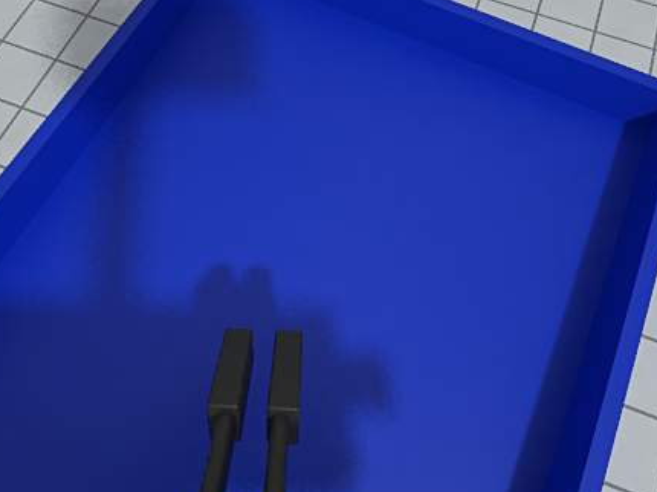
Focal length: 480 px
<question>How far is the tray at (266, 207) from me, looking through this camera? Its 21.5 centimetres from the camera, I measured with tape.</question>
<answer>21.5 centimetres.</answer>
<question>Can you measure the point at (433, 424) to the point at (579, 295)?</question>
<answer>8.5 centimetres.</answer>
